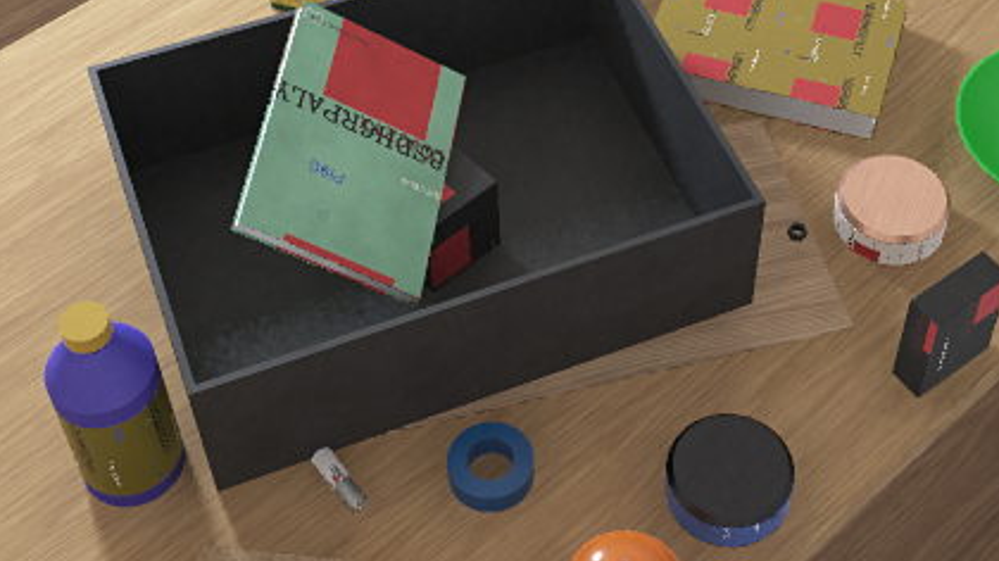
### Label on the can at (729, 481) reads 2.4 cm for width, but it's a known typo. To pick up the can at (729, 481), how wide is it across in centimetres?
8.3 cm.

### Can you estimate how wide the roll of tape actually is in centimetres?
5.7 cm.

